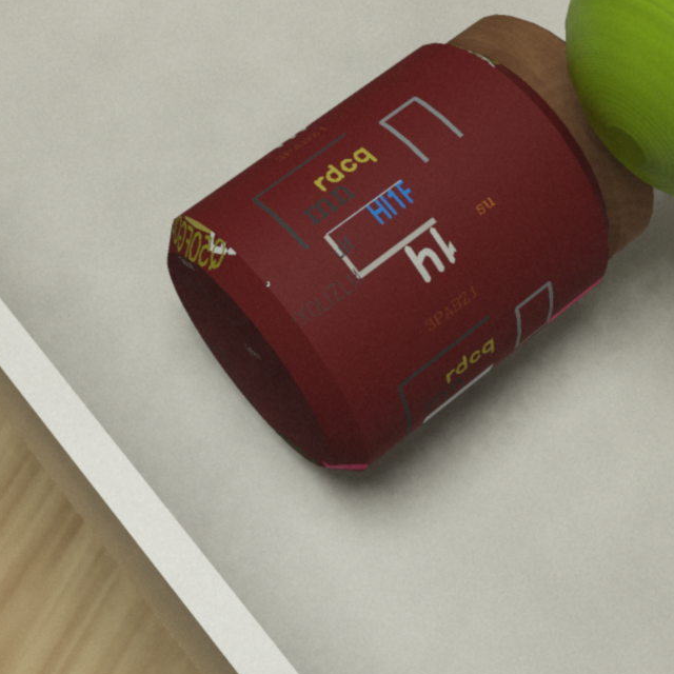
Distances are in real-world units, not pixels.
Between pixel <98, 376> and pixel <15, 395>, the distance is 10.7 cm.
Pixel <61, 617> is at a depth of 33.3 cm.
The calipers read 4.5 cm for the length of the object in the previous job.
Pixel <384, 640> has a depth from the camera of 32.8 cm.
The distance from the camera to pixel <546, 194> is 30.1 cm.
